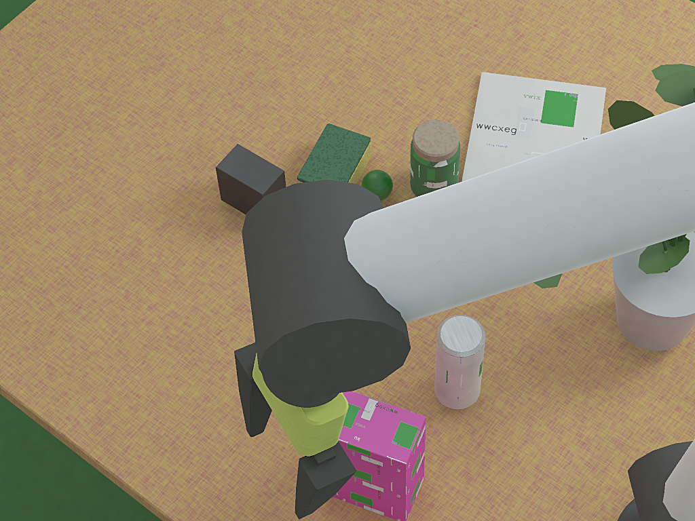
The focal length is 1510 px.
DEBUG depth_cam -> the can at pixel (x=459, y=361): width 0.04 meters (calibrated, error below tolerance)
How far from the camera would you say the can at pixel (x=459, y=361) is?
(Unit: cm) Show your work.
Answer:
Physical size = 4.0 cm (your figure)
Edge pixels: (436, 361), (483, 363)
Size in the image = √((483 − 436)² + (363 − 361)²) = 47 px
Depth = focal length × physical size / size in the image = 1510 × 4.0 / 47 = 128.5 cm
